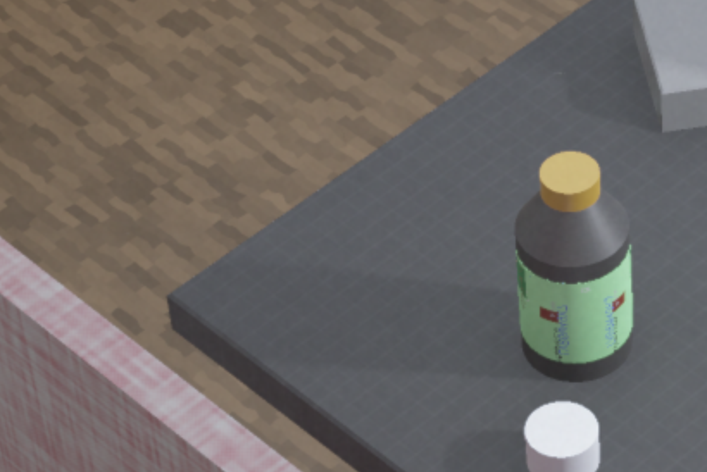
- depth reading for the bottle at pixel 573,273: 5.6 ft
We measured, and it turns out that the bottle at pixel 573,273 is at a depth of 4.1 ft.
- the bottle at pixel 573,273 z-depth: 4.1 ft
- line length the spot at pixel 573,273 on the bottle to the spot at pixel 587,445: 0.2 ft
